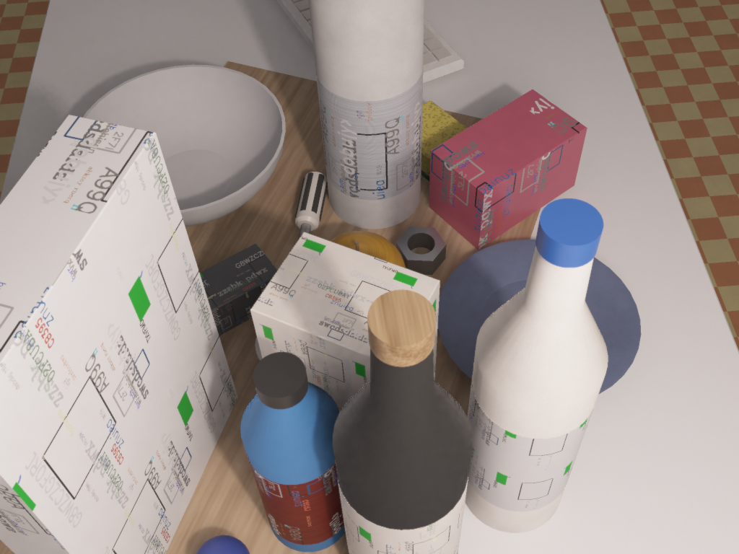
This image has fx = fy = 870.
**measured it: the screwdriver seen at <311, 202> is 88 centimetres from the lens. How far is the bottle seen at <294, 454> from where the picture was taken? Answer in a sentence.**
The z-distance from the camera to the bottle seen at <294, 454> is 56 centimetres.

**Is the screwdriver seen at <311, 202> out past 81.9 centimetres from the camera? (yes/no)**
yes

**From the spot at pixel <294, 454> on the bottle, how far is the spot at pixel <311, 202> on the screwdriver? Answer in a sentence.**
Between the spot at pixel <294, 454> on the bottle and the spot at pixel <311, 202> on the screwdriver, the distance is 37.2 centimetres.

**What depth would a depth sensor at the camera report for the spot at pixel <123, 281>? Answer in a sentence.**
The distance between the lens and the spot at pixel <123, 281> is 52.2 centimetres.

